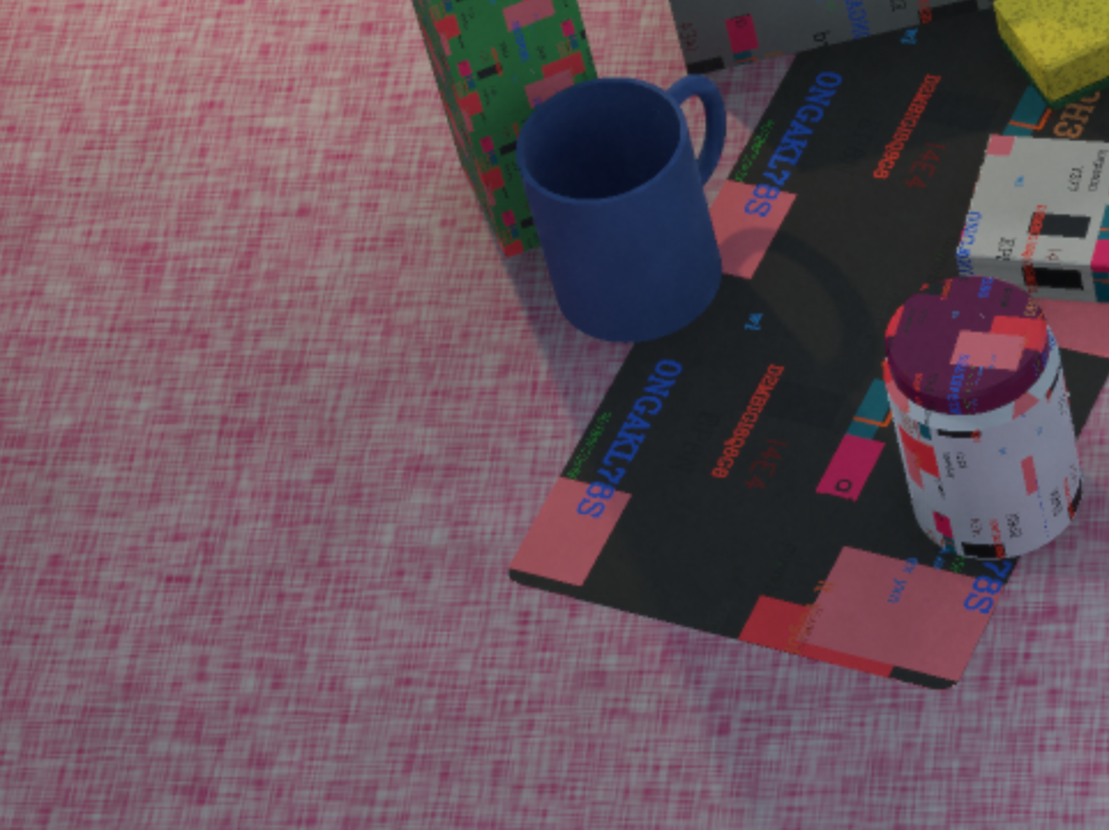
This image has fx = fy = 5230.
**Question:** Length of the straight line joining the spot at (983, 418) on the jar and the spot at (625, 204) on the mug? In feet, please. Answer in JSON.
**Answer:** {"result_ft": 0.7}

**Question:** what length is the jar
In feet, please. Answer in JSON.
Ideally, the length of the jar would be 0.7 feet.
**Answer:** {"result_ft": 0.4}

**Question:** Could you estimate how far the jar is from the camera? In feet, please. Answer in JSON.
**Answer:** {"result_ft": 7.4}

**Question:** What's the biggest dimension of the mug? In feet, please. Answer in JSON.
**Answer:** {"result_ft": 0.4}

